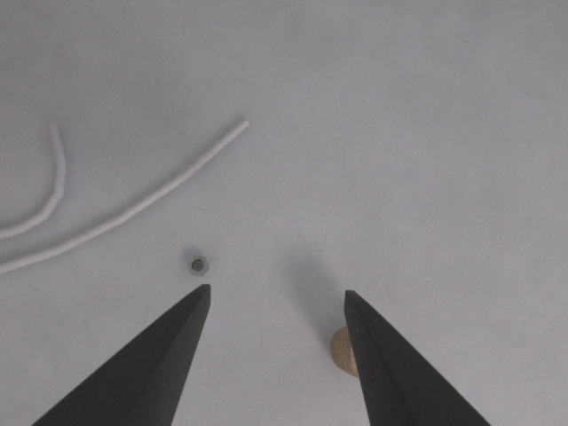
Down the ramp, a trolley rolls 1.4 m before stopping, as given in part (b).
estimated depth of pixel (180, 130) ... 0.275 m
